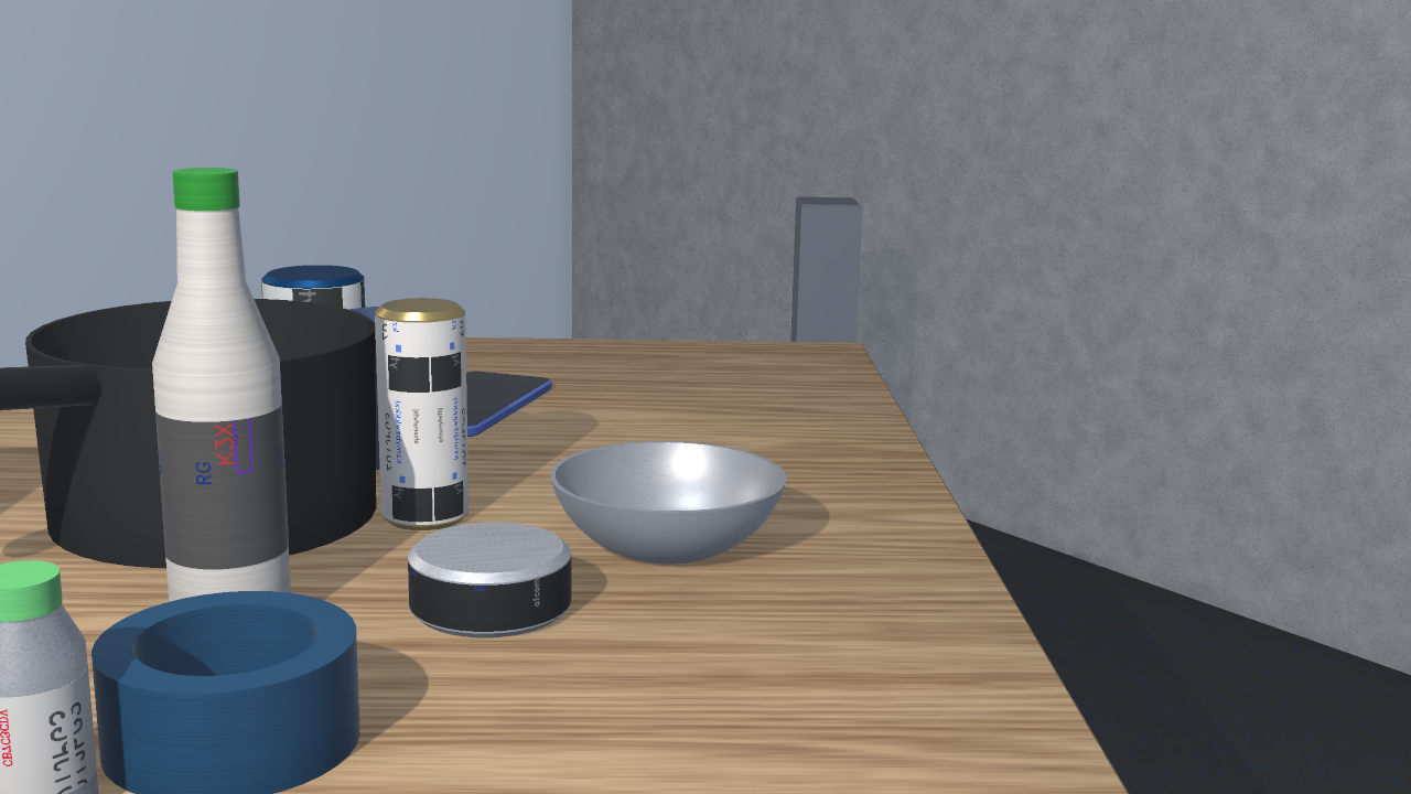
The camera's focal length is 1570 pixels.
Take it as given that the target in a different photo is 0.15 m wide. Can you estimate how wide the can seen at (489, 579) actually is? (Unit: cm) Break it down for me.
Depth ≈ 80.3 cm
Edges: (408, 579), (570, 579)
Size in the image = 570 - 408 = 162 px
Actual size = depth × size in the image / focal length = 80.3 × 162 / 1570 = 8.3 cm
